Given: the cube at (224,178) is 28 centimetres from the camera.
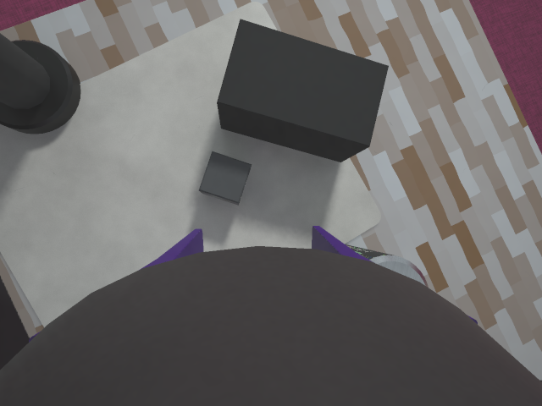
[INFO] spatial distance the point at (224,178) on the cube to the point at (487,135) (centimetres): 29
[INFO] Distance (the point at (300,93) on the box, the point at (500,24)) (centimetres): 126
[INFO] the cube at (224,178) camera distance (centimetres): 28
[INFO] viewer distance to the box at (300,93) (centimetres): 25
